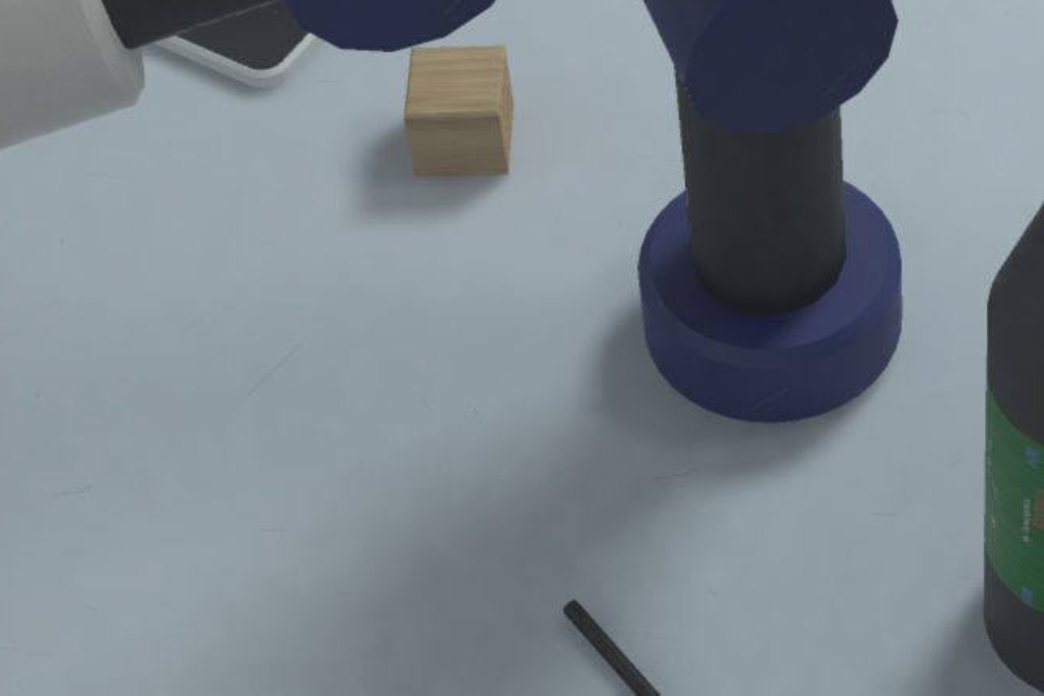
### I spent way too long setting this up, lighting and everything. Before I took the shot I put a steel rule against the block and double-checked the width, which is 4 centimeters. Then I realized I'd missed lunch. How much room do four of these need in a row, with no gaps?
16 centimeters

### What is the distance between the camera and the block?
about 114.2 centimeters

